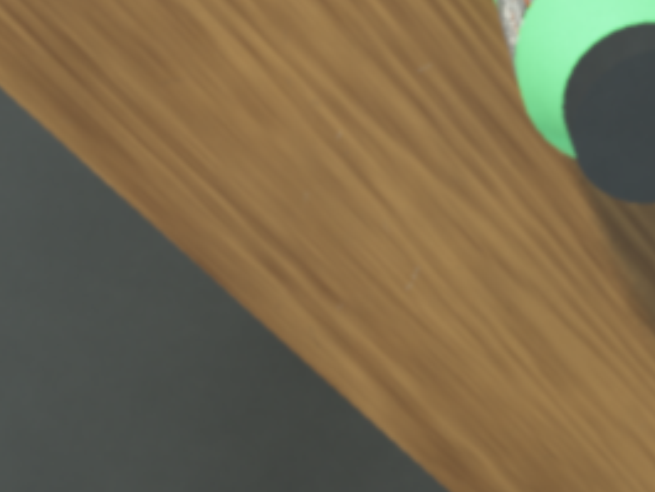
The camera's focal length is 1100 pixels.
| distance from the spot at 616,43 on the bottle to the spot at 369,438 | 187 mm |
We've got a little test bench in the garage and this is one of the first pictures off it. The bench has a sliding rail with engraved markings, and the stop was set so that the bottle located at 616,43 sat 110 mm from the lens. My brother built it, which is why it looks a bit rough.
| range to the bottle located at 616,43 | 110 mm |
